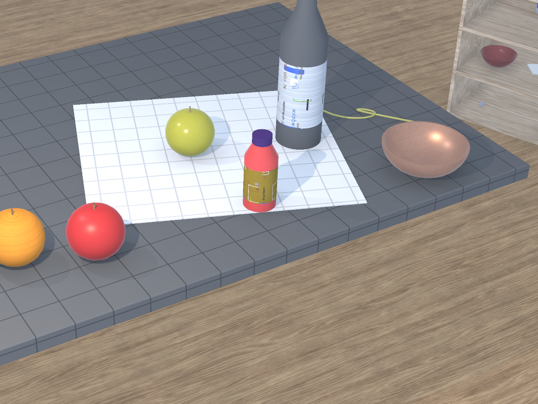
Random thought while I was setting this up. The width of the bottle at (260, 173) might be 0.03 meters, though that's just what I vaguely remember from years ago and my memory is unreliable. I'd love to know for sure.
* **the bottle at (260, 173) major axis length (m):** 0.13
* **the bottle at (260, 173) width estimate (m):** 0.05
